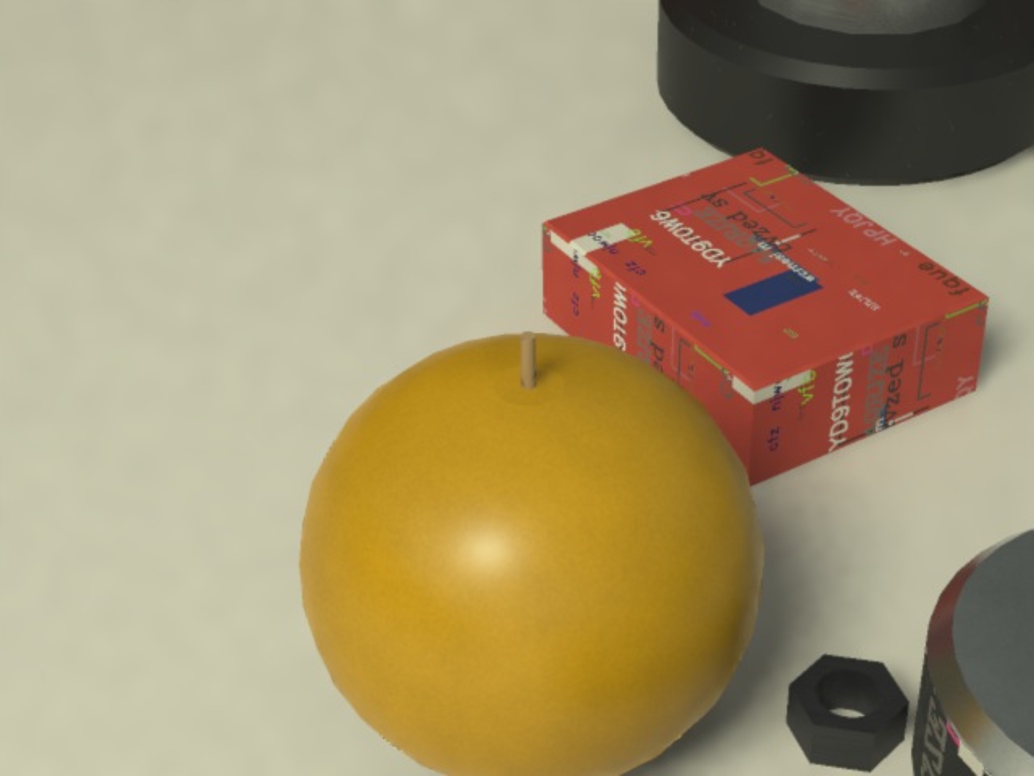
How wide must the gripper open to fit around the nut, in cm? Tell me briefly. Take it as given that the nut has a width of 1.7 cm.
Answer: 1.7 centimeters
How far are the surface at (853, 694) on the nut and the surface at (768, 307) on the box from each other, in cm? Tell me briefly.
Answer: It comes to 7.9 centimeters.
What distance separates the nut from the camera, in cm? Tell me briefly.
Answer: 29.7 centimeters from the camera.
